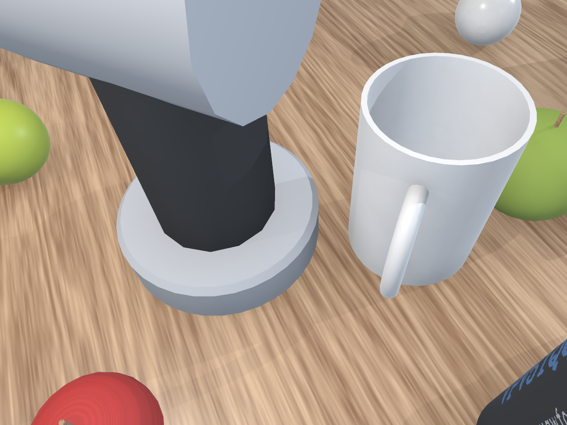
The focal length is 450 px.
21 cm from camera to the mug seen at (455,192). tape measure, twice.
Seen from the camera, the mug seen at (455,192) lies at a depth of 21 cm.
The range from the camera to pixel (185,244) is 27 cm.
